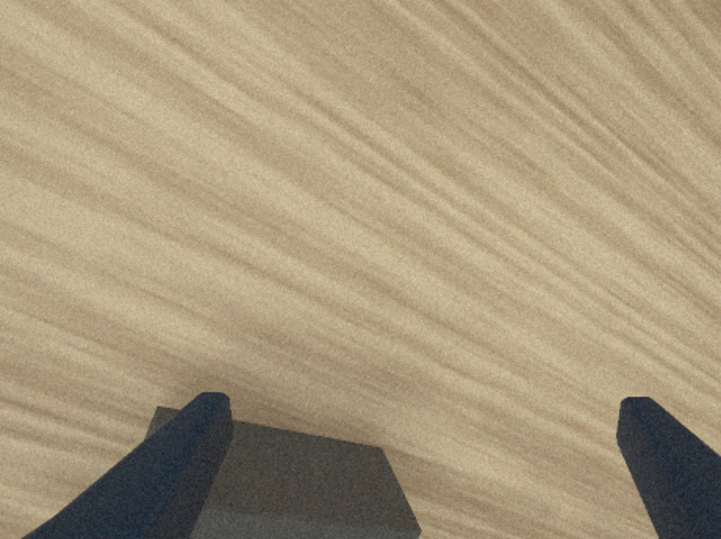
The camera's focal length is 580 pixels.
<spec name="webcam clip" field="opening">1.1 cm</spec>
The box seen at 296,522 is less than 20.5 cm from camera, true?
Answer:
Yes
